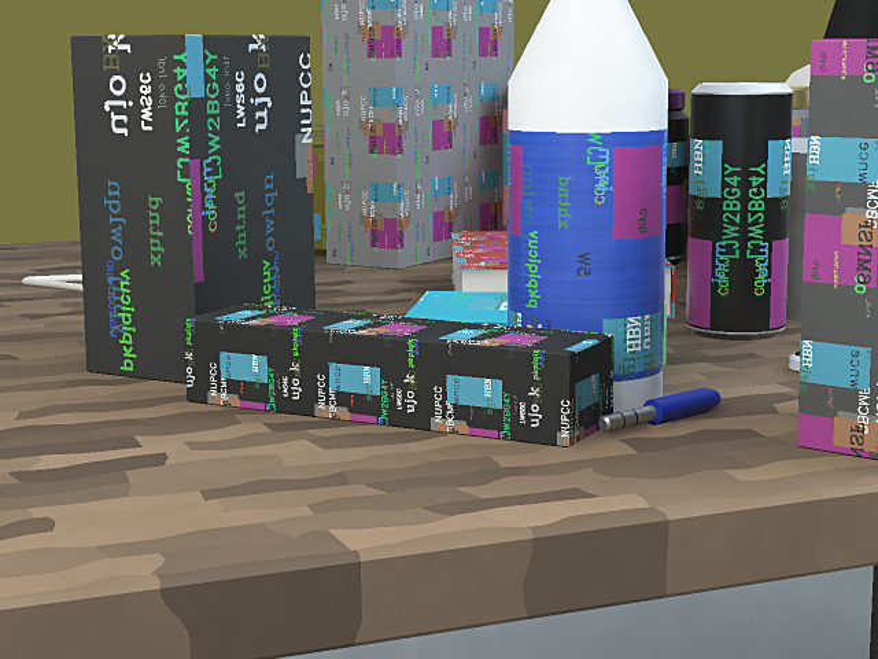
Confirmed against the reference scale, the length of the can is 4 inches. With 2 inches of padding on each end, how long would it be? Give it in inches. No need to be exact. 8 inches.
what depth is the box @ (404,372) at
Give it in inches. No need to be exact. 19 inches.
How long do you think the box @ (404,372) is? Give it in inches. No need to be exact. 6 inches.
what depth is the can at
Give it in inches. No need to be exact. 24 inches.
